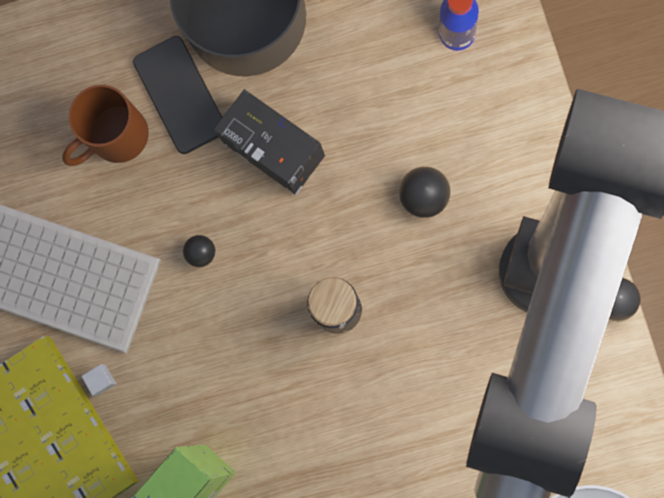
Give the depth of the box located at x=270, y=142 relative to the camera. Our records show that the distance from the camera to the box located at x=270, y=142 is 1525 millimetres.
1525 millimetres

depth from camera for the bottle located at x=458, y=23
1508 millimetres

